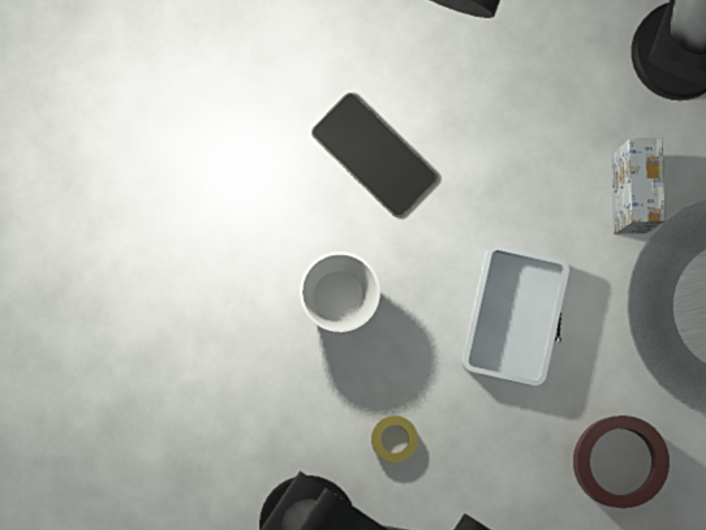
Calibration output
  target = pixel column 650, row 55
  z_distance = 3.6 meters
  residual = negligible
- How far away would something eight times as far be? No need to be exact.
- That comes to 28.8 meters.
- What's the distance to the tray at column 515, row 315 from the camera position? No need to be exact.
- The depth is 3.8 meters.
